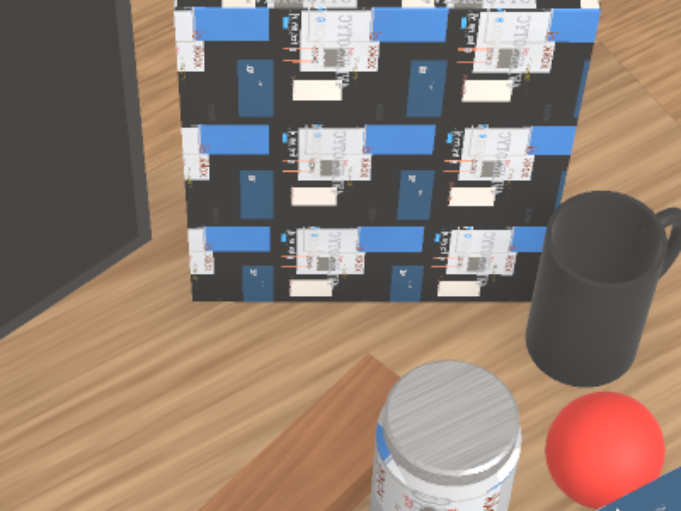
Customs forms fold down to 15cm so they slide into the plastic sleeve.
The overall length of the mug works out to 11.8cm.
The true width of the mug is 6.5cm.
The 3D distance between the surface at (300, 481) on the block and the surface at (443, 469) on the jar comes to 11.9cm.
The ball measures 6.4cm across.
